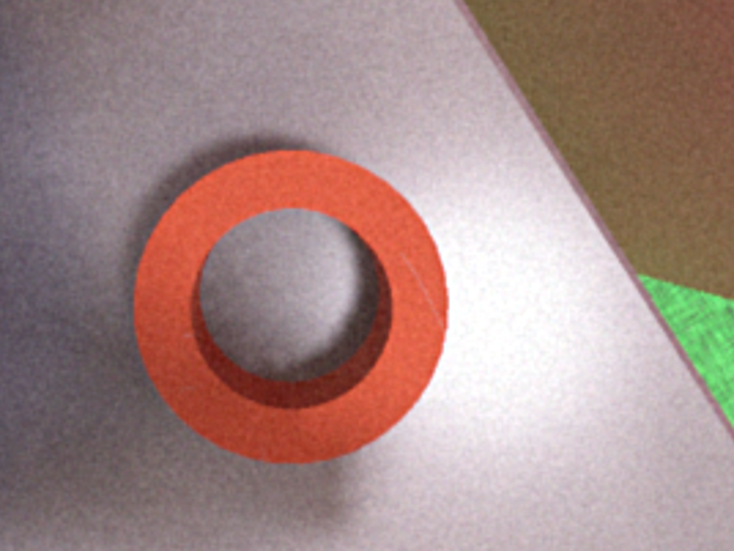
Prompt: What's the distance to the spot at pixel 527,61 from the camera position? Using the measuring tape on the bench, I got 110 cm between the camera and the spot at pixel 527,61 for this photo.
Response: The spot at pixel 527,61 sits 110 cm from the camera.

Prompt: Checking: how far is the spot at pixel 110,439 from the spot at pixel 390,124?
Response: The 3D distance between the spot at pixel 110,439 and the spot at pixel 390,124 comes to 9 cm.

